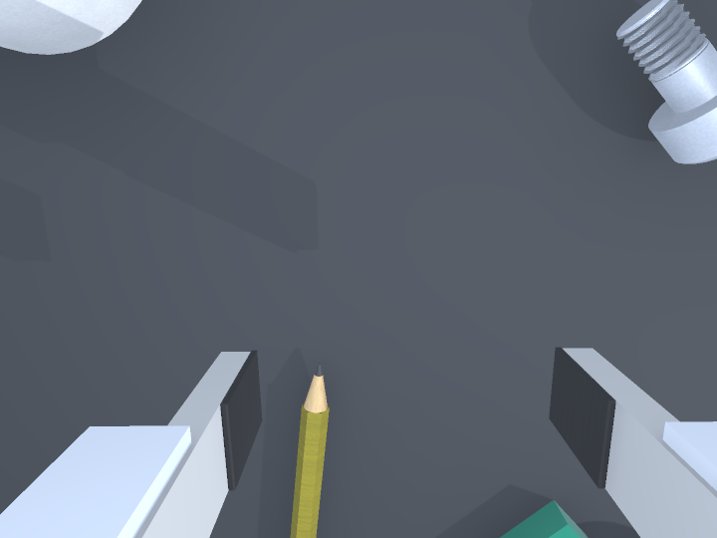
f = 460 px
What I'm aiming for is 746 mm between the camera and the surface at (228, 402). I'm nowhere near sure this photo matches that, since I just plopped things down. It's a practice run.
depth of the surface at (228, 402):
95 mm
